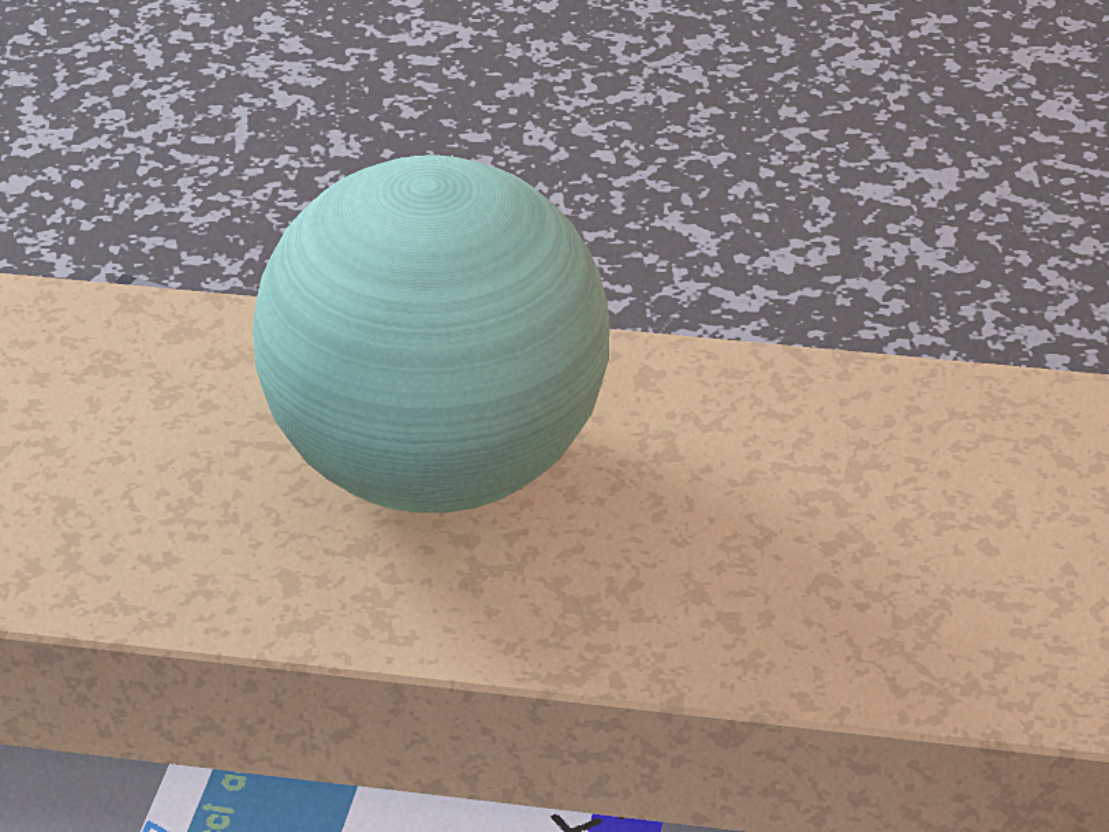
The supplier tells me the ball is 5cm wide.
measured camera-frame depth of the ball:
40cm
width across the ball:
5cm
